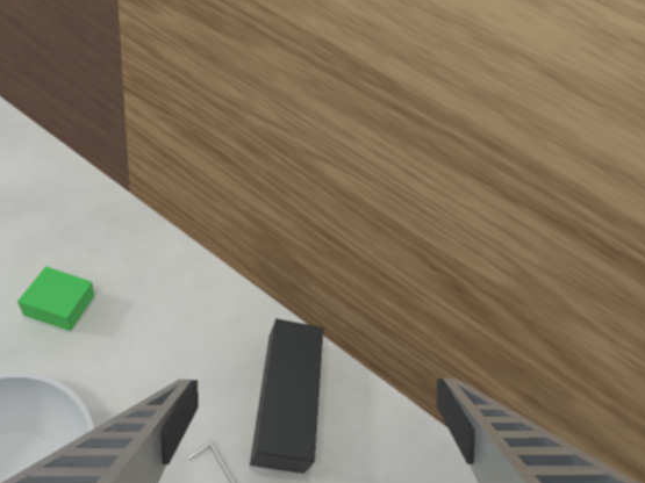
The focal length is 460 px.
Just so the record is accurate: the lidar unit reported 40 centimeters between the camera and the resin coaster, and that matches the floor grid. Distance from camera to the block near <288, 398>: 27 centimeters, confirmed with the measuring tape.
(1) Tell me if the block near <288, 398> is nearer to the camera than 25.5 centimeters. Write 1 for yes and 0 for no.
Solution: 0
